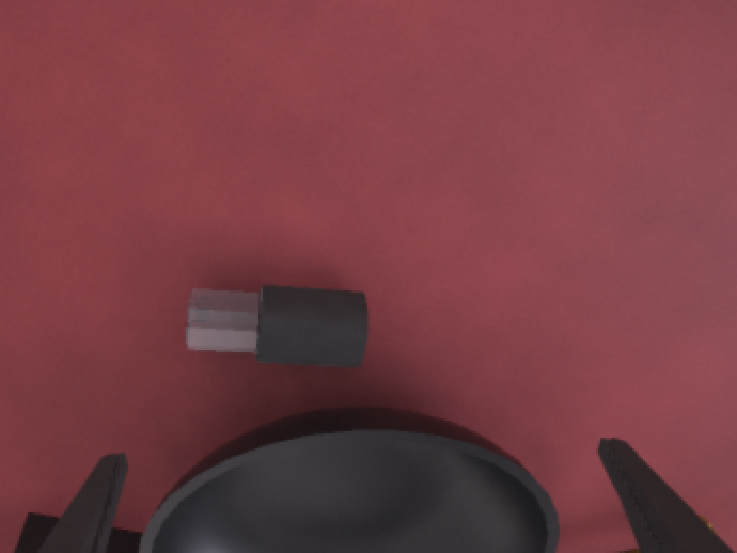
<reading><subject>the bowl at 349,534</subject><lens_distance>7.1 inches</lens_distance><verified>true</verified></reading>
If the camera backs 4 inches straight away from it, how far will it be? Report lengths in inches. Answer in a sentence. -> It works out to 11.1 inches.
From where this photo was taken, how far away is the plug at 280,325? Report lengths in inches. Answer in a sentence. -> The camera is 4.6 inches from the plug at 280,325.
